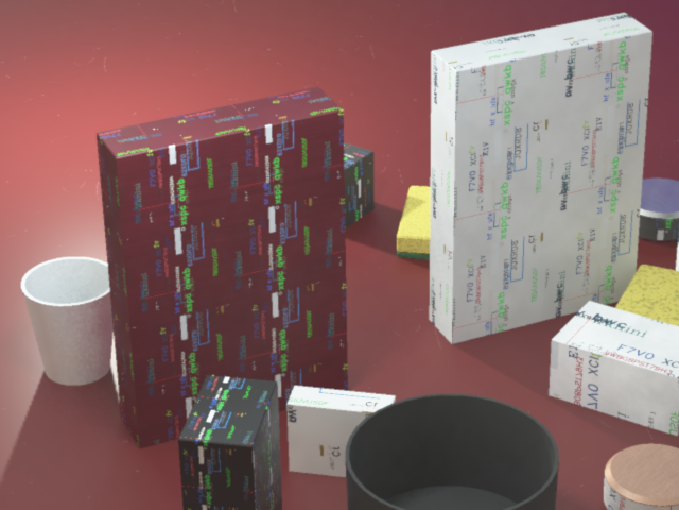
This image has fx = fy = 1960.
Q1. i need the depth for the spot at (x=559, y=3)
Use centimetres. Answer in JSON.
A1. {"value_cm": 259}

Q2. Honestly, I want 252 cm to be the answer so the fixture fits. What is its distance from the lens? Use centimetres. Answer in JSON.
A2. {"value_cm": 259}

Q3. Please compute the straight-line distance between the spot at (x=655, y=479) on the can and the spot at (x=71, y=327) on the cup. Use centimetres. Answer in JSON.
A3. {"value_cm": 54}

